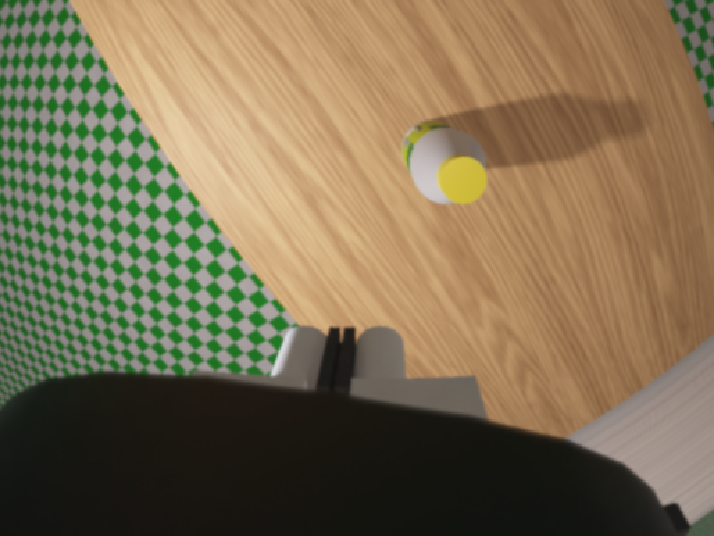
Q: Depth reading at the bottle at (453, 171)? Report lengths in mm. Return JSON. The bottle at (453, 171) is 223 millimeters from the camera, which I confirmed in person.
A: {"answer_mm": 223}
